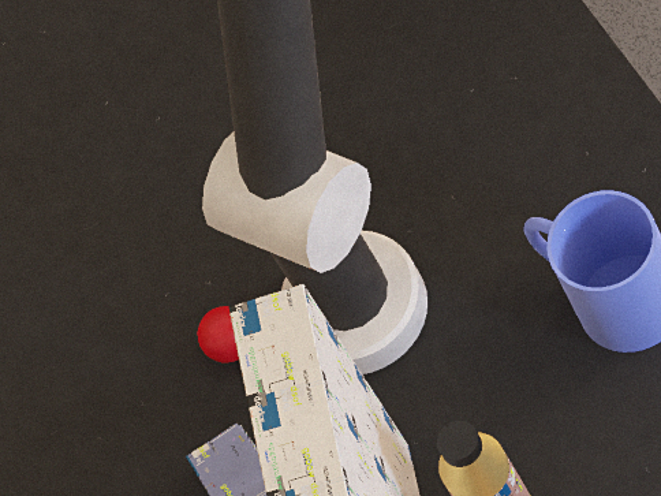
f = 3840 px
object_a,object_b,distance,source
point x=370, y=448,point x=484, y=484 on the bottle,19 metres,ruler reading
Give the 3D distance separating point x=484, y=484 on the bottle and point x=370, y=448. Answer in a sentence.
I think there's been a mix-up: it looks like 0.09 metres, not 19 metres.
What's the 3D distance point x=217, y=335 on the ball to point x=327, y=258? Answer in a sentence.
My estimate is 0.19 metres.
